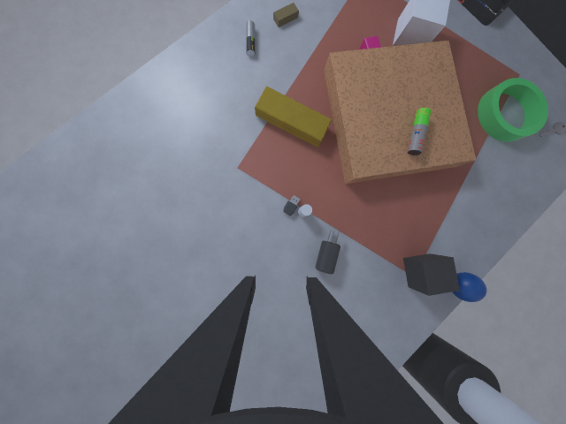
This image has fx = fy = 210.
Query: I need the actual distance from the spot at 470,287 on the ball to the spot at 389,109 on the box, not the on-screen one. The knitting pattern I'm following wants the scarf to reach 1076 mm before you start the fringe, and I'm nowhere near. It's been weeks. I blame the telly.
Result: 283 mm.
